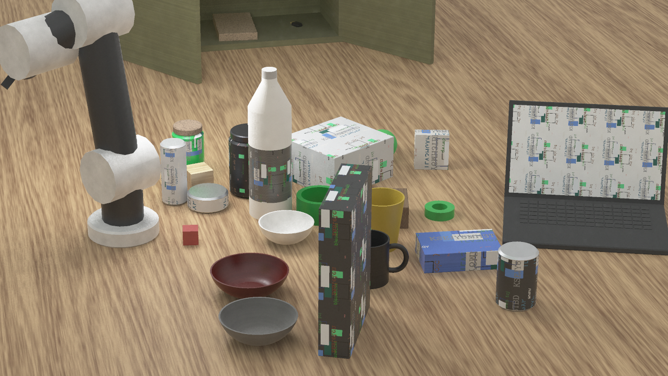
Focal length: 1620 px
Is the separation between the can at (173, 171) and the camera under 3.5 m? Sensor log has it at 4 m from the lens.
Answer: no
